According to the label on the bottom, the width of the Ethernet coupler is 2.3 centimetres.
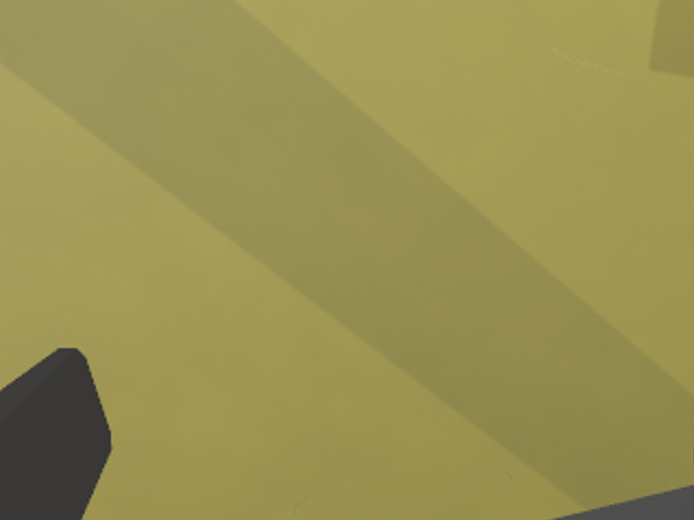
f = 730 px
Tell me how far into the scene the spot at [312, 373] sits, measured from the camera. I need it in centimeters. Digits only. 25.9
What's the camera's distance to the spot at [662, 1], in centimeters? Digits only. 17.5
